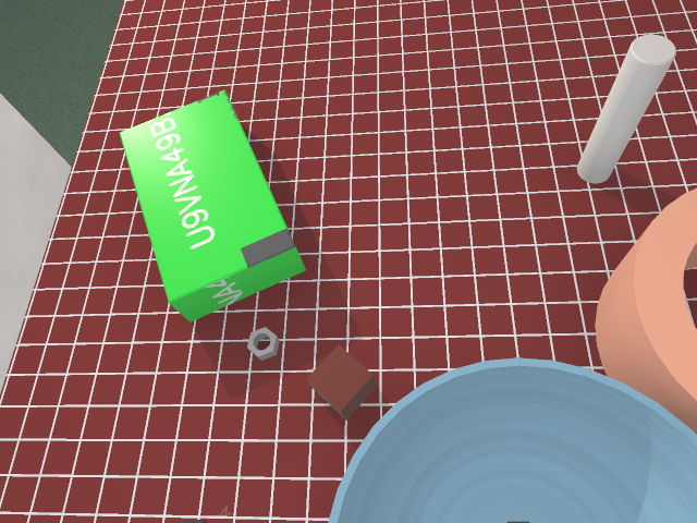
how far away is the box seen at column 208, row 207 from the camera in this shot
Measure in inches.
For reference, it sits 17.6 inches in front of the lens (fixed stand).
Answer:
17.6 inches
